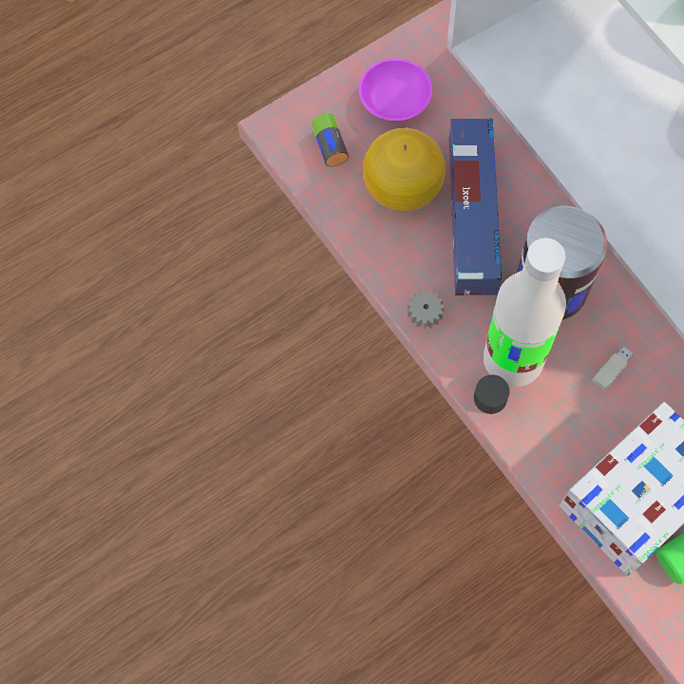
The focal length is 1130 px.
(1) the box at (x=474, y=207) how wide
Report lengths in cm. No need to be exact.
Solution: 5
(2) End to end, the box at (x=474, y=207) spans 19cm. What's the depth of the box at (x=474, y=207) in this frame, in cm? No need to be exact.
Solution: 114
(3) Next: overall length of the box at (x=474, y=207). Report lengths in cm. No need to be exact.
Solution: 19
